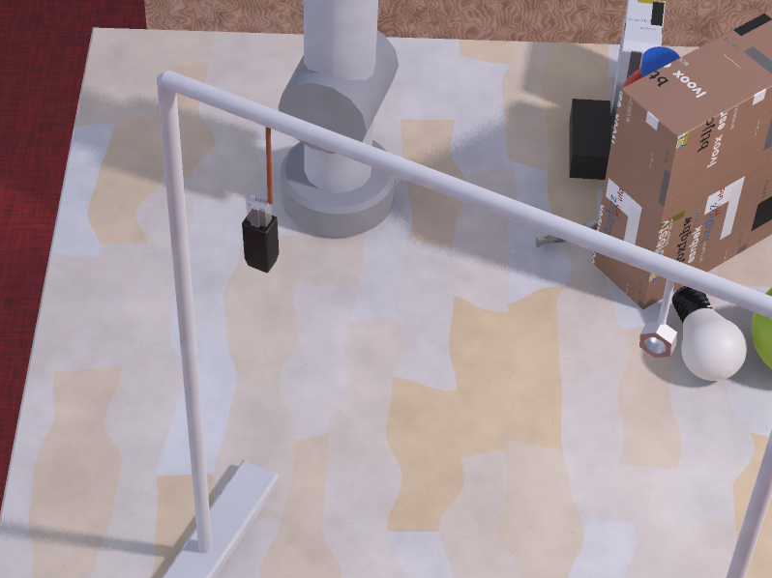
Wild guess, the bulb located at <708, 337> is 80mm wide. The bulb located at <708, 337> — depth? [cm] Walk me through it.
Real size: about 4.1 cm
Edges: (682, 355), (721, 316)
Size in the image = sqrt((721 - 682)^2 + (355 - 316)^2) = 55 px
Focal length: about 1890 px
Distance = focal length * real size / size in the image = 1890 * 4.1 / 55 = 140.9 cm
